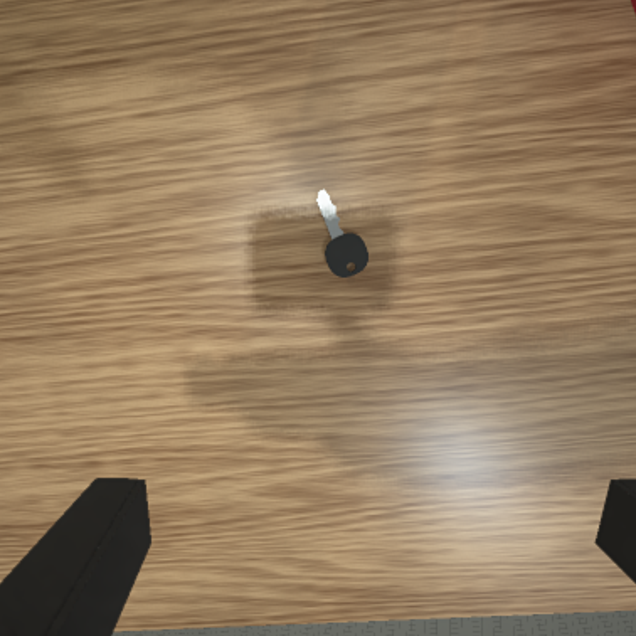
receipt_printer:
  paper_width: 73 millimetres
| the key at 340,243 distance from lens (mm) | 180 |
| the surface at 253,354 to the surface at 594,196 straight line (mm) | 162 |
